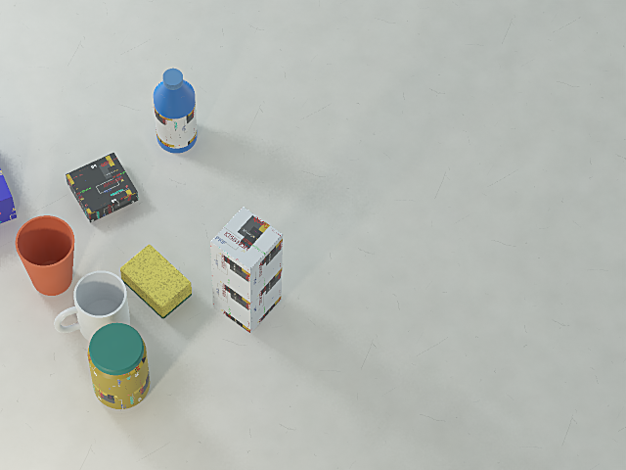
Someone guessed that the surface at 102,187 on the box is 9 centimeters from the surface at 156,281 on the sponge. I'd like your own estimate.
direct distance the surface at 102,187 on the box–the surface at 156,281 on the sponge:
19 centimeters.
